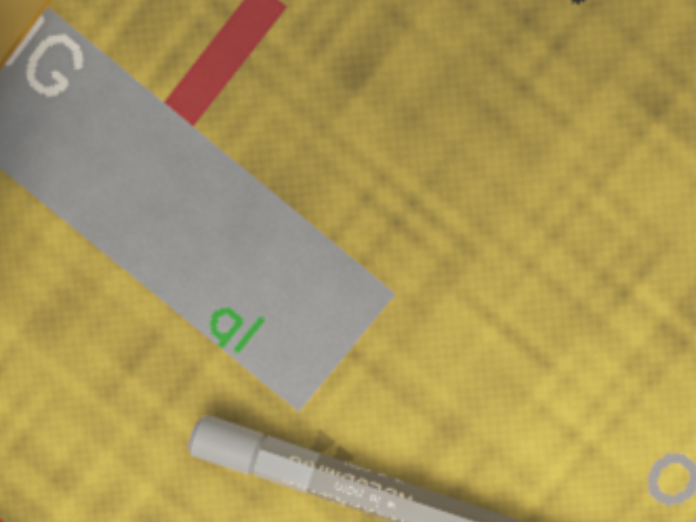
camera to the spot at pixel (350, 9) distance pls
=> About 0.189 metres
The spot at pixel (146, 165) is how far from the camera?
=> About 0.195 metres
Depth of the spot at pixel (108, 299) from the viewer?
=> About 0.197 metres
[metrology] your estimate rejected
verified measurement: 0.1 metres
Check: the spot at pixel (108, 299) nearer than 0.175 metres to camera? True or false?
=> True
